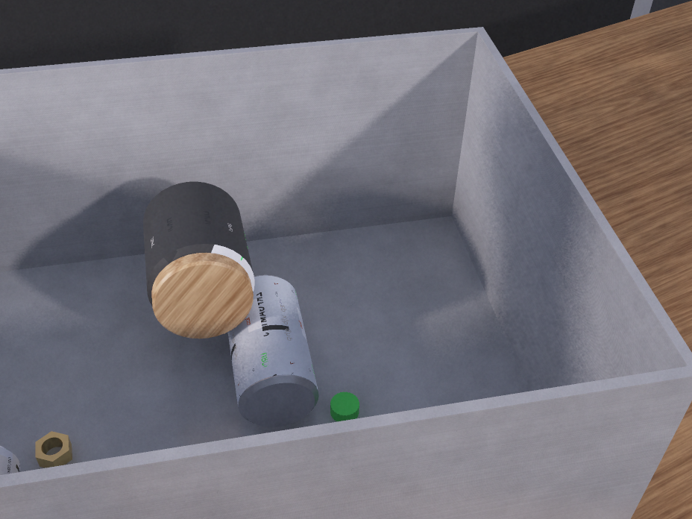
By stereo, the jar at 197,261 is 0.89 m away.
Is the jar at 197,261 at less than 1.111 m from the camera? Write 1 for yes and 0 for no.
1
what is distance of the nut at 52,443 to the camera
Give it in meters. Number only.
0.933
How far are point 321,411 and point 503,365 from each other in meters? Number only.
0.236
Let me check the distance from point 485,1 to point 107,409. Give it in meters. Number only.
1.5
